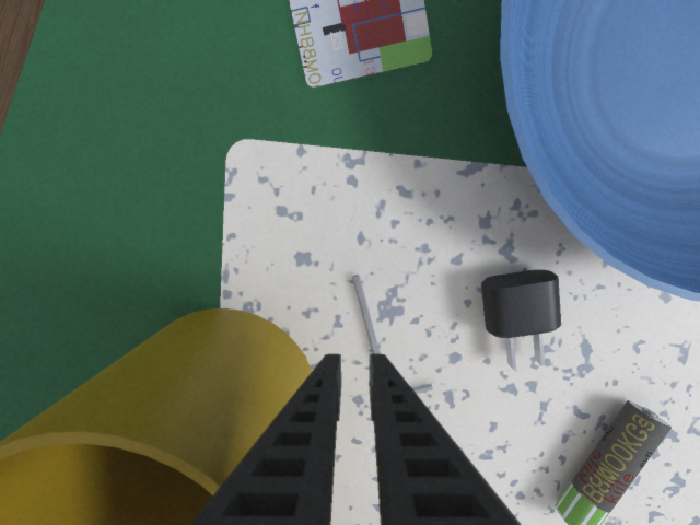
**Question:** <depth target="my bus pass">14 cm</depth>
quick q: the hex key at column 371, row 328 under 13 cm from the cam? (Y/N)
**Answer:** N

